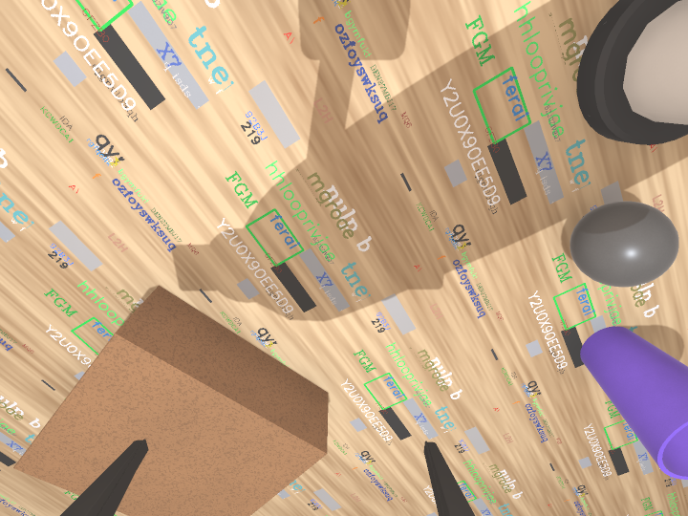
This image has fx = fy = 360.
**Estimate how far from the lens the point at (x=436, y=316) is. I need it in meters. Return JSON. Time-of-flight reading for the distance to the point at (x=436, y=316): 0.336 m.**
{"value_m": 0.336}

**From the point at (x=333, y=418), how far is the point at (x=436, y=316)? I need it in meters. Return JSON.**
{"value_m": 0.164}

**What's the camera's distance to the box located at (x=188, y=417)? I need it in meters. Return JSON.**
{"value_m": 0.285}

